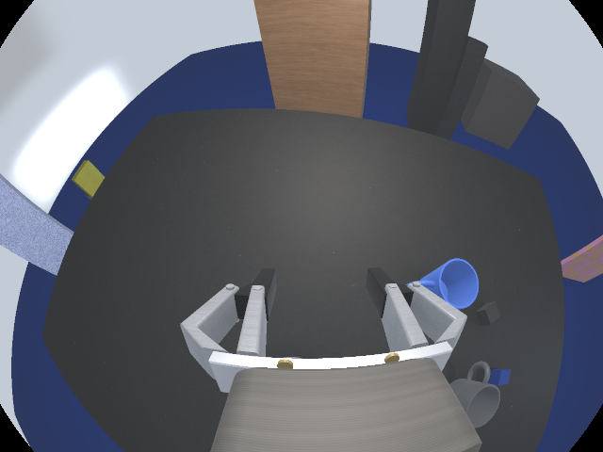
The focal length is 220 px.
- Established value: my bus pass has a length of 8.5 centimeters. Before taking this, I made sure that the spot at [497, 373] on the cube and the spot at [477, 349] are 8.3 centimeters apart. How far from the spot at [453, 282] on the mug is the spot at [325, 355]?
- 28.5 centimeters.
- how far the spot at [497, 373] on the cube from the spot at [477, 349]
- 8.3 centimeters.
